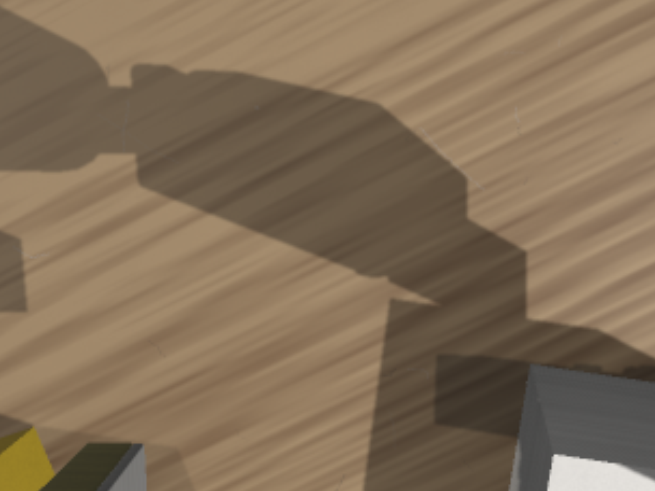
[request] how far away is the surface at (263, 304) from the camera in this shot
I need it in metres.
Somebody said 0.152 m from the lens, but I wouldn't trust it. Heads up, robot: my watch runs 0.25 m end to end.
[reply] 0.211 m.
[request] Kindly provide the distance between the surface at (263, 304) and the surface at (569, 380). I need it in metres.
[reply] 0.08 m.
